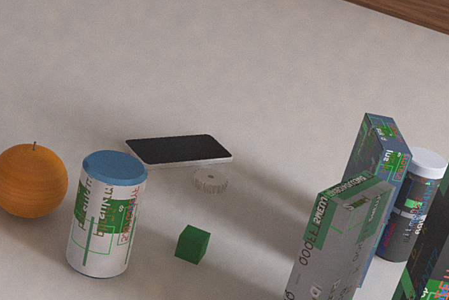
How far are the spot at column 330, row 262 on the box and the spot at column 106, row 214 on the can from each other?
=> 22.8 centimetres.
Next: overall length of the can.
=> 13.3 centimetres.
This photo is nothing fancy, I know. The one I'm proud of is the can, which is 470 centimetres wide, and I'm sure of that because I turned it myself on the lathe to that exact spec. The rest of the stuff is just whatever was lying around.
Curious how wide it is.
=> Roughly 6.5 centimetres. The 470 centimetres figure must have the wrong number or unit.
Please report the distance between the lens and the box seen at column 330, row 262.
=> 84 centimetres.
